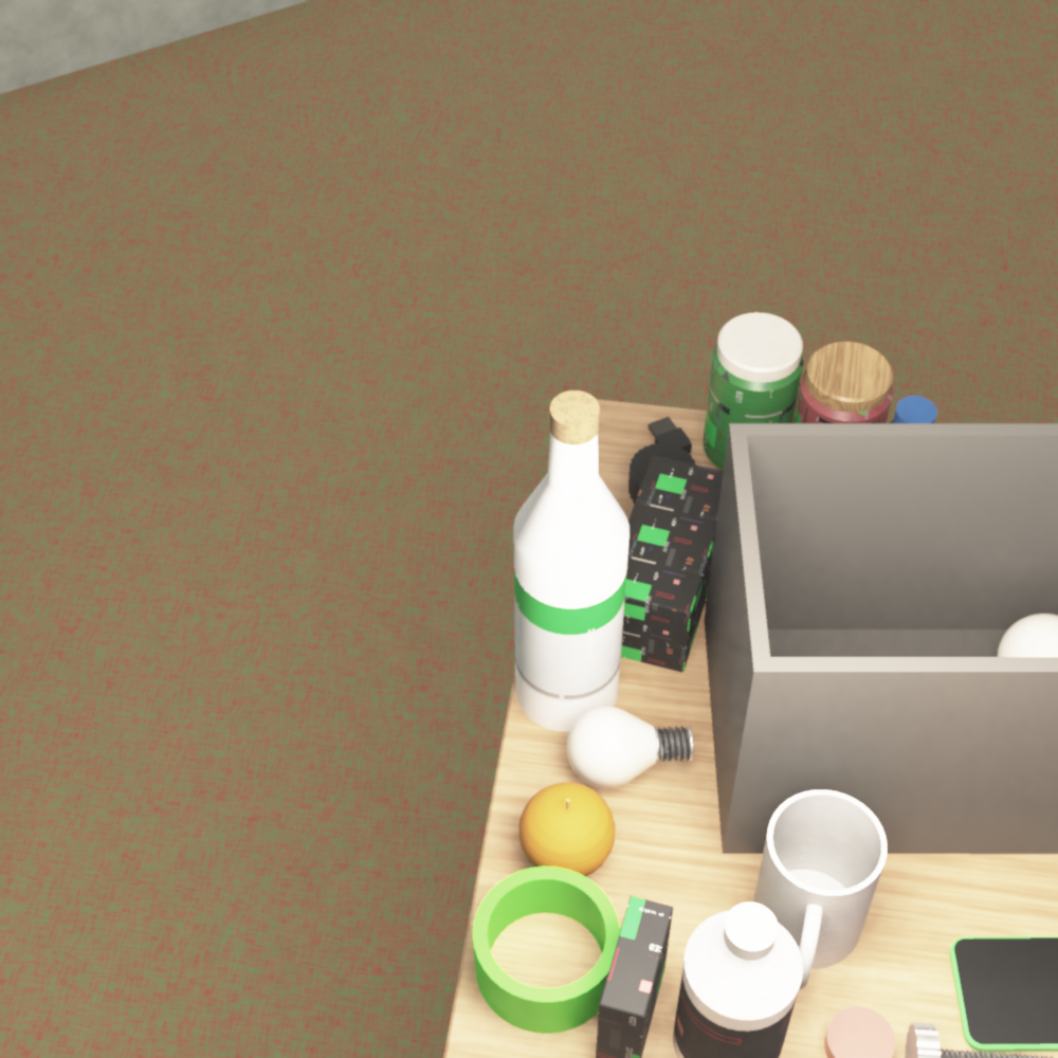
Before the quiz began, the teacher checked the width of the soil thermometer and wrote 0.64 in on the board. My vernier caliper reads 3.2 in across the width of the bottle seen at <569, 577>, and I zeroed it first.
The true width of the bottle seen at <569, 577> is 3.2 in.
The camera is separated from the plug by 62.1 in.
